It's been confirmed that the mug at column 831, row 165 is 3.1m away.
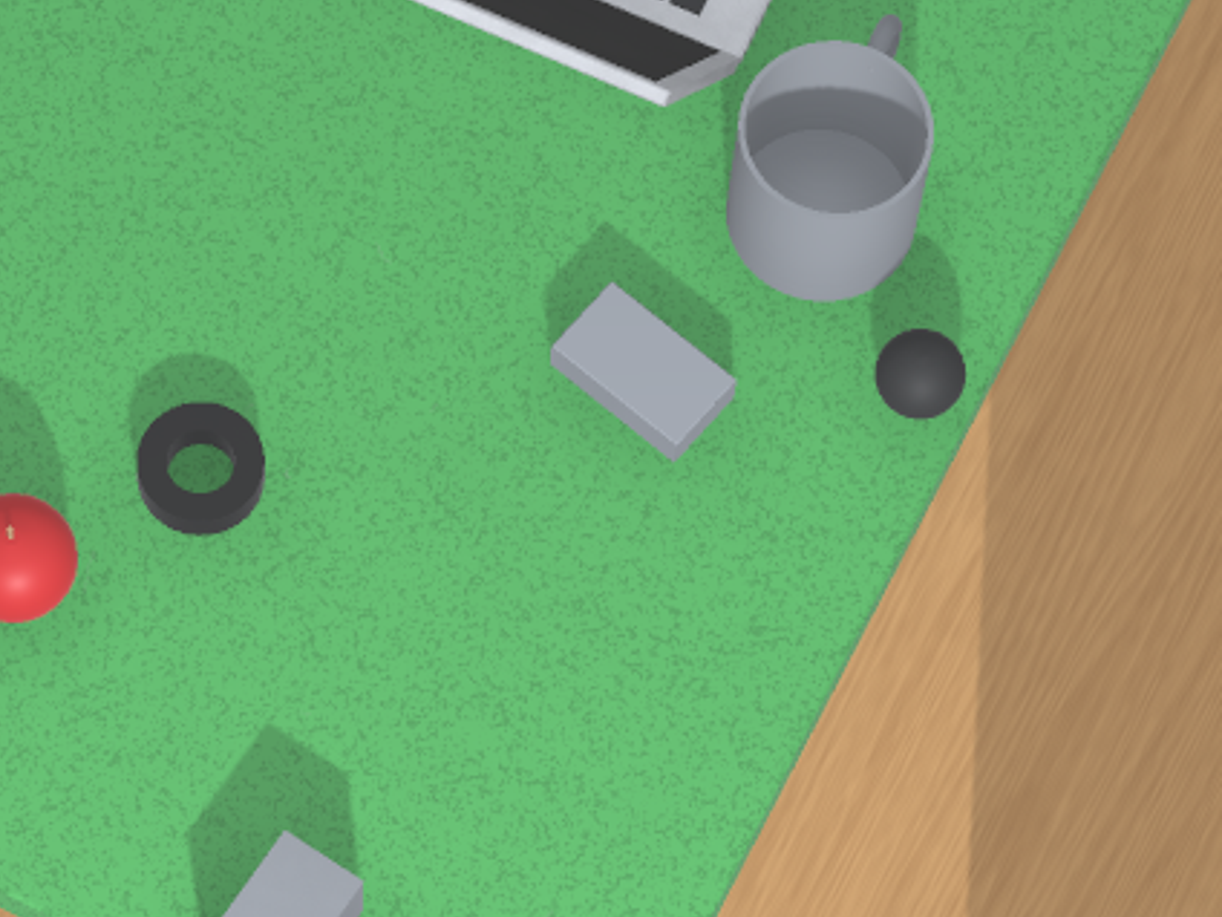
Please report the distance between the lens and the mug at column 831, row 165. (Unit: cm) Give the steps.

Depth ≈ 310.0 cm, as given
There's nothing to calculate: the depth is 310.0 cm.
